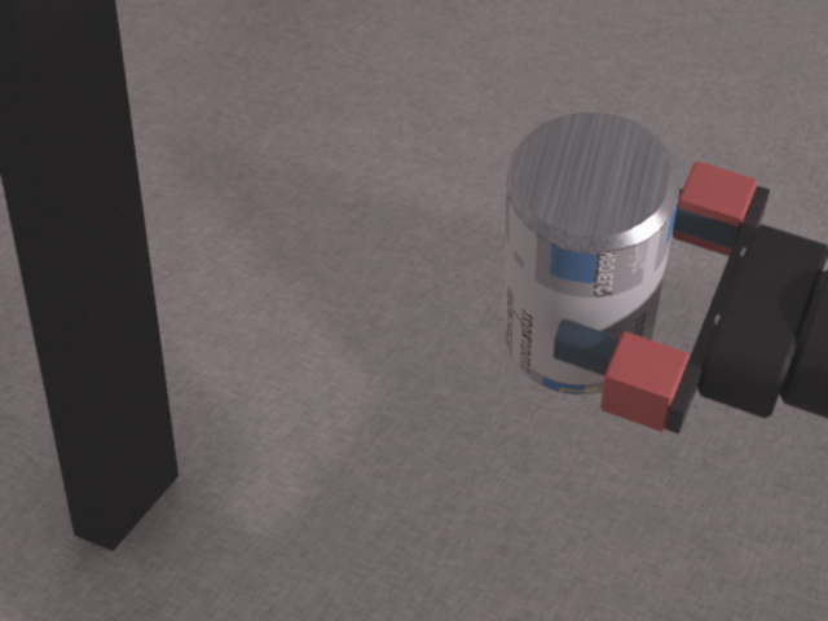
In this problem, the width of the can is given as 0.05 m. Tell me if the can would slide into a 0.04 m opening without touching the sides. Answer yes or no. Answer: No.
